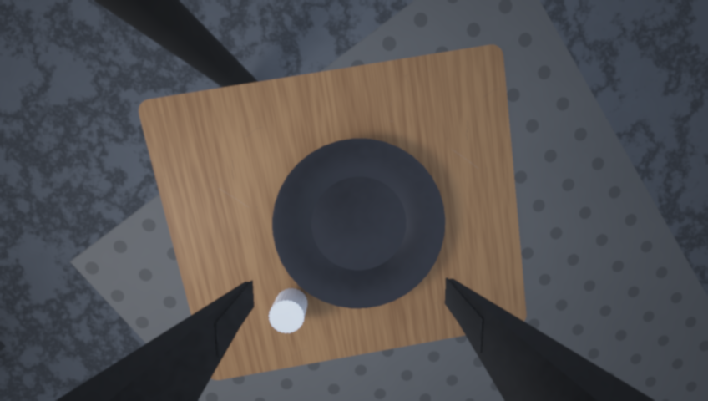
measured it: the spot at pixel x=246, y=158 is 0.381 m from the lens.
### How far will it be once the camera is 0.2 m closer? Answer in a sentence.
Going by the figure you gave, it's 0.181 m.

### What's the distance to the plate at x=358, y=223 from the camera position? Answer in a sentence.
The plate at x=358, y=223 has a depth from the camera of 0.394 m.

